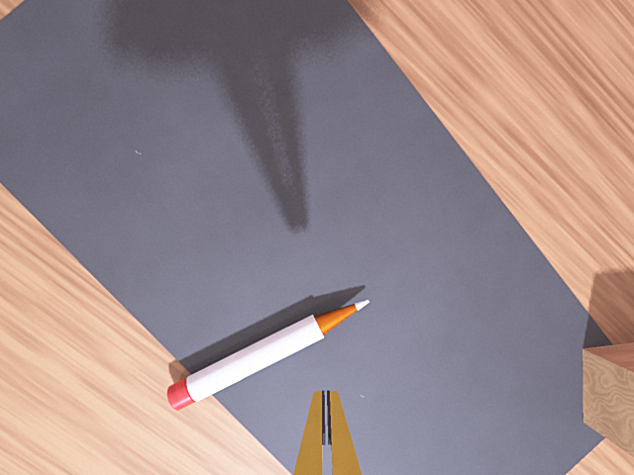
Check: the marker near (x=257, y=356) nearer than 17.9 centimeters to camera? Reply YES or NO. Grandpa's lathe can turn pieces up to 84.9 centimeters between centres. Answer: NO
